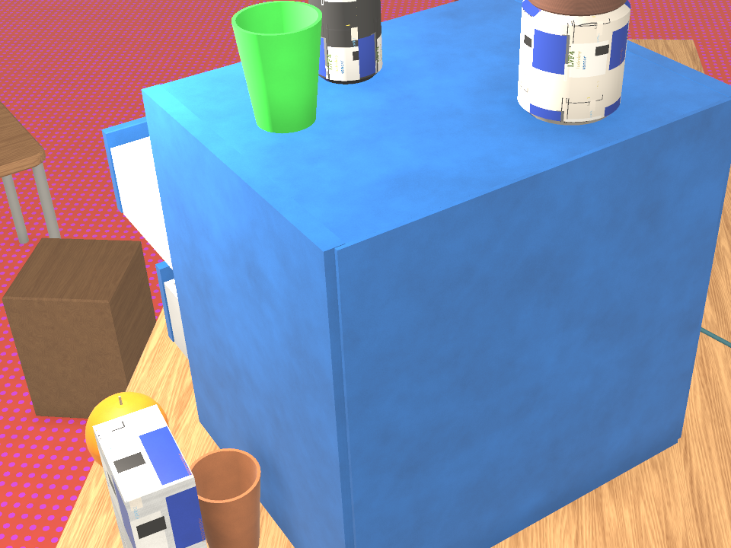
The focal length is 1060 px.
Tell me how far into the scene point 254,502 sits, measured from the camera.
Measured from the camera, point 254,502 is 37 in away.

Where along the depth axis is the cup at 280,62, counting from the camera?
Measured from the camera, the cup at 280,62 is 31.2 in away.

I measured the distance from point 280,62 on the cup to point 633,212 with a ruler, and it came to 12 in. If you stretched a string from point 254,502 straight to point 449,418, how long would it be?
The vector from point 254,502 to point 449,418 has a length of 8.2 in.

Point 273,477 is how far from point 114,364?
The segment joining point 114,364 and point 273,477 has a length of 58.3 in.

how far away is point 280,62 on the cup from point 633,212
From point 280,62 on the cup to point 633,212 it is 12 in.

